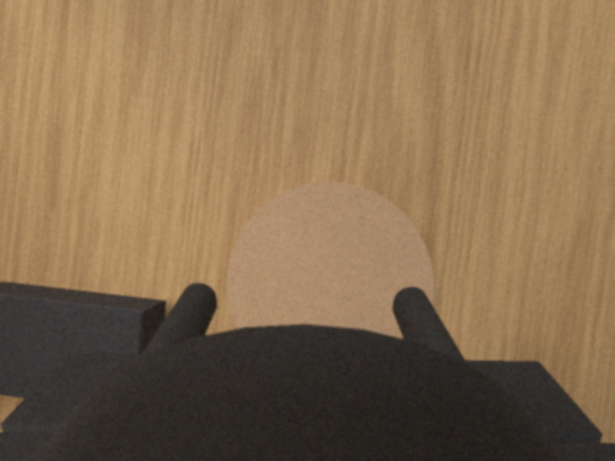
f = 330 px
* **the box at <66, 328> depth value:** 142 millimeters
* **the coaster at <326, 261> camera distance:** 153 millimeters
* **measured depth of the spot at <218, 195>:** 159 millimeters
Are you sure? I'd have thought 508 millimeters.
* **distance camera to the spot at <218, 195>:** 159 millimeters
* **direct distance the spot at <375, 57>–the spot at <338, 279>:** 106 millimeters
